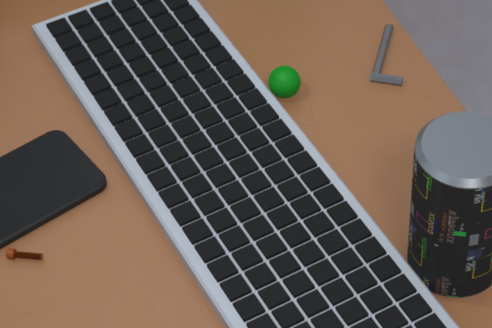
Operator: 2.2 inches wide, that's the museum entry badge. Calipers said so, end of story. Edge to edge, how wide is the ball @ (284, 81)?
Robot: 0.9 inches
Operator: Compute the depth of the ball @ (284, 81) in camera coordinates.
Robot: 37.6 inches
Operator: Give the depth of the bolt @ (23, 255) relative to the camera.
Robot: 33.9 inches
